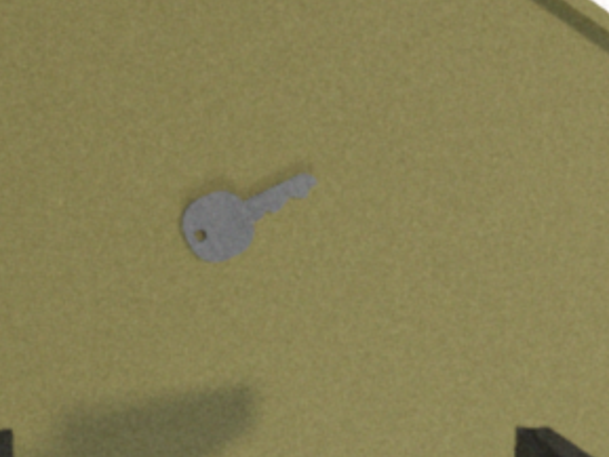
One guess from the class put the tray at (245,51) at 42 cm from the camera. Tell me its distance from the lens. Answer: 24.9 cm
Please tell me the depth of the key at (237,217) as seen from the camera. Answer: 25.3 cm
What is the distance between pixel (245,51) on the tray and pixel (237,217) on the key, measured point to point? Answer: 5.1 cm
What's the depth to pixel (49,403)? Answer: 26.5 cm
